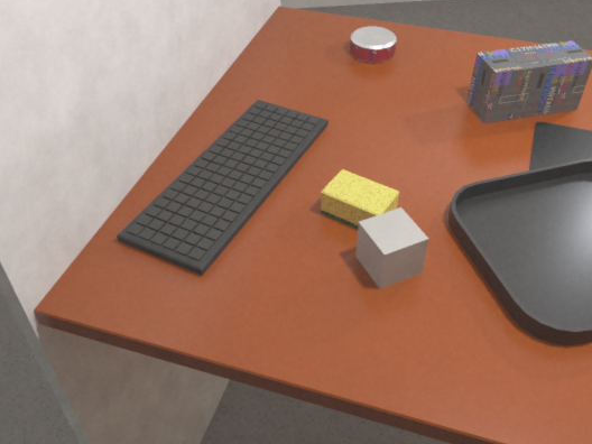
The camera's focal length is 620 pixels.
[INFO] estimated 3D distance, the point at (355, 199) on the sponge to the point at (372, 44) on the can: 43.2 centimetres
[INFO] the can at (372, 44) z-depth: 110.9 centimetres
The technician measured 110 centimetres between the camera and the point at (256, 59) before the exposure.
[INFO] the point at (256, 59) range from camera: 110 centimetres
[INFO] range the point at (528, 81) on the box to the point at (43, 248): 71.1 centimetres
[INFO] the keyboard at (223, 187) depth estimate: 82.1 centimetres
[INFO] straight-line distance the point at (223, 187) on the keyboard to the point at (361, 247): 21.2 centimetres
